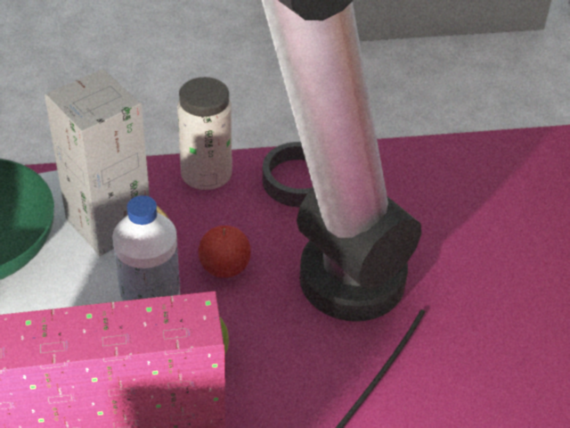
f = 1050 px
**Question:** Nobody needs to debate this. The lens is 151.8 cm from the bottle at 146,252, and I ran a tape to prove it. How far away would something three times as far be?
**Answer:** Going by the figure you gave, it's 455.4 cm.

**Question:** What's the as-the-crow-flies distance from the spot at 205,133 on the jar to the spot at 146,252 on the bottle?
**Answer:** Straight line: 28 cm.

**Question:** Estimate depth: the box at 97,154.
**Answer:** 155.7 cm from the camera.

